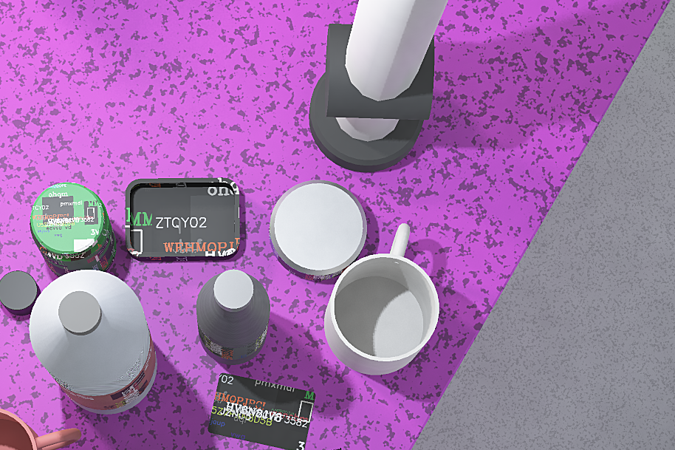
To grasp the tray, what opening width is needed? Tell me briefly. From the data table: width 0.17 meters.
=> The physical width of the tray comes out to 0.17 meters.
